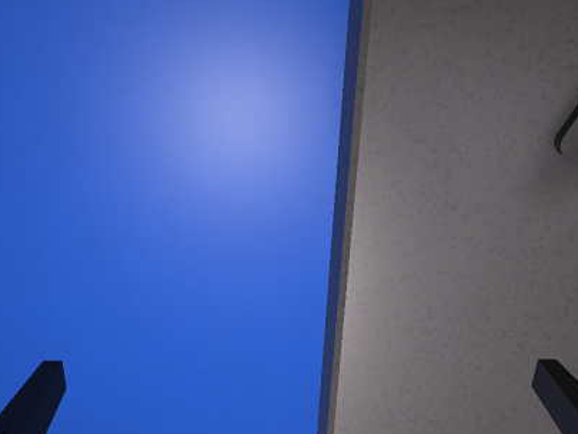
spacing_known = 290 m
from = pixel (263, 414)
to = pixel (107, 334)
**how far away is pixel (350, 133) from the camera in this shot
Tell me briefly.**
Somewhere near 159 millimetres.

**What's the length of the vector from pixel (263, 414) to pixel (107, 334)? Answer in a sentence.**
I think there's been a mix-up: it looks like 291 millimetres, not 290 m.

